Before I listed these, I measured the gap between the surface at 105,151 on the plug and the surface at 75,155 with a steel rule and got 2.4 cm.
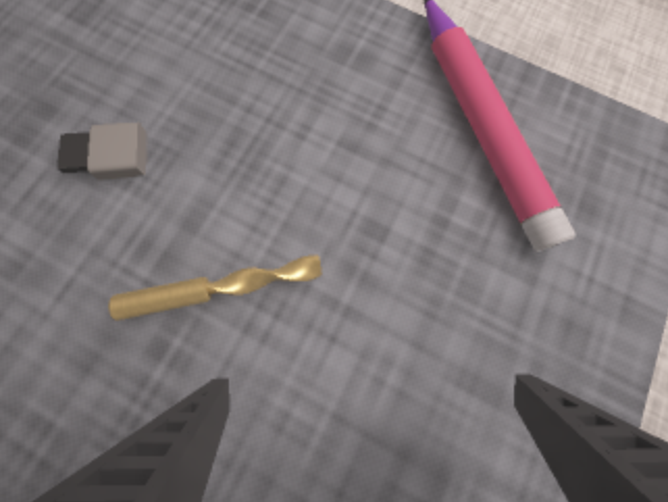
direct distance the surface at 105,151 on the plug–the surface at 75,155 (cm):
2.4
